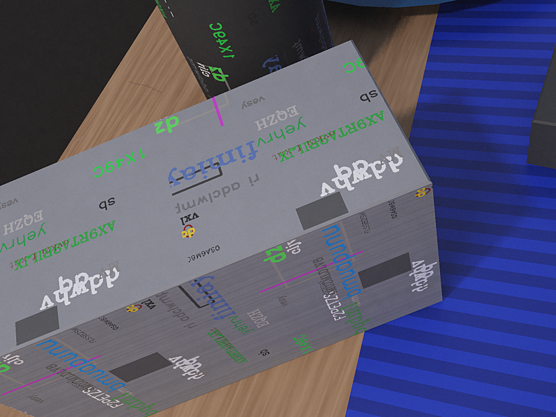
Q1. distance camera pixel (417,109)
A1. 308 millimetres

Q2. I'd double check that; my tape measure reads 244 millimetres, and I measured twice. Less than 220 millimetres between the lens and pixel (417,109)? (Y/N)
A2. N

